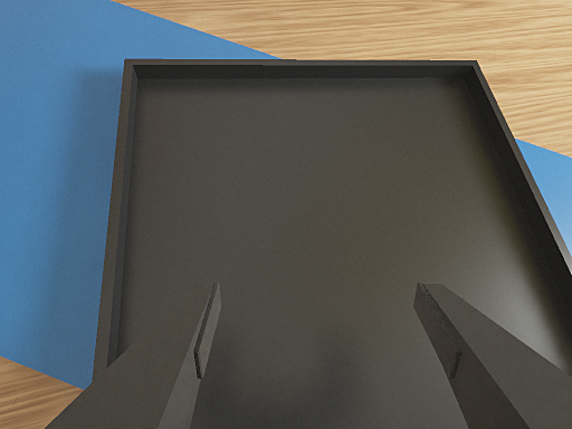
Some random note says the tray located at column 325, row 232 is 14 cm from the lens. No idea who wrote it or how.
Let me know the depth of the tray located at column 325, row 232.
18 cm
